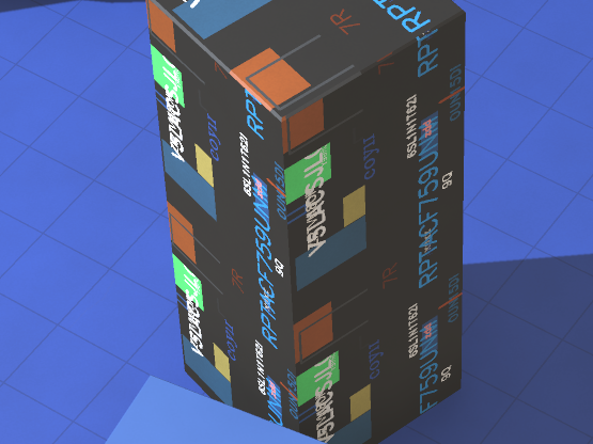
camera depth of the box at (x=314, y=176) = 888 mm
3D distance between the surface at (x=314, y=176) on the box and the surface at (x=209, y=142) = 42 mm
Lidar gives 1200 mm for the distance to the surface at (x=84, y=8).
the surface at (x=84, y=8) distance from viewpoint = 1200 mm
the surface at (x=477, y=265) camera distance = 1104 mm
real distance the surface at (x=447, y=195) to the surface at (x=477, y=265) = 132 mm
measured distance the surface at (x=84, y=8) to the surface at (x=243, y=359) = 237 mm
